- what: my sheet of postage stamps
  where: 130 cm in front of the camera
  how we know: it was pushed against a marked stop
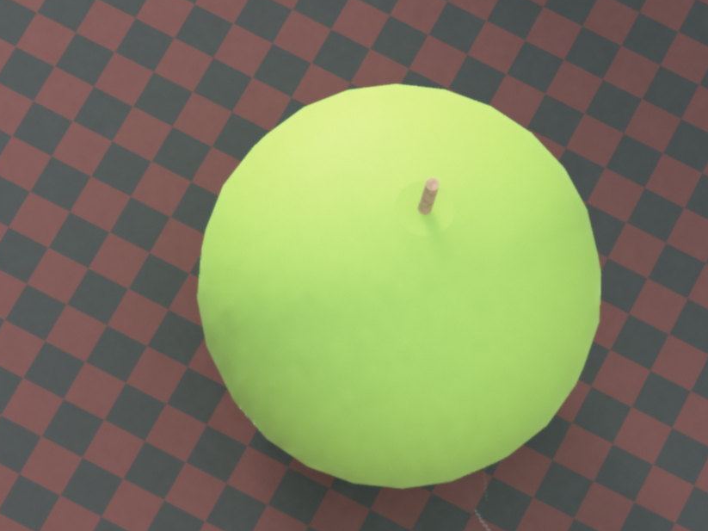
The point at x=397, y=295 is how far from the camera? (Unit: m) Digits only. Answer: 0.694
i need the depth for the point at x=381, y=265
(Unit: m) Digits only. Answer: 0.695
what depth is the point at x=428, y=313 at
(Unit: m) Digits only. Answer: 0.695
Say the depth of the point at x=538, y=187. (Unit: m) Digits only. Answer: 0.71
